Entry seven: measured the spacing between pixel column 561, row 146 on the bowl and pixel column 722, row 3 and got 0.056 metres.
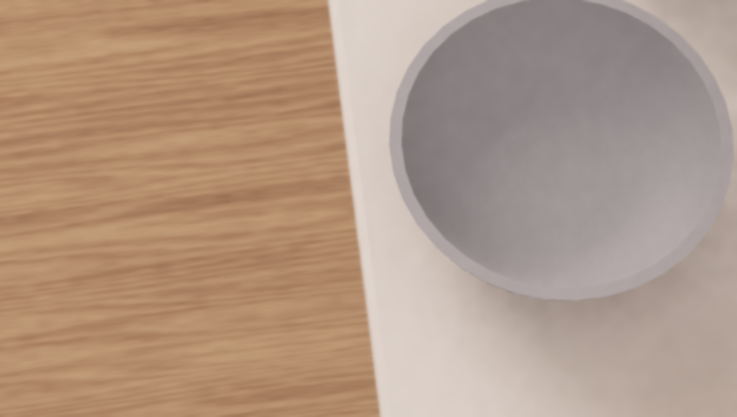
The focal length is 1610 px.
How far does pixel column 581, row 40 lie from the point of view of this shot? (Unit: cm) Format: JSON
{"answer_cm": 36.6}

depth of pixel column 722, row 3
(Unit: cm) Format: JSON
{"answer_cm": 38.3}

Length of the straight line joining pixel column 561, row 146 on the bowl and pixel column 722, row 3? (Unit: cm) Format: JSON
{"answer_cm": 5.6}

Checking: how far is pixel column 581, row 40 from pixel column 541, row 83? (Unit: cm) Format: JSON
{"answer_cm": 1.4}

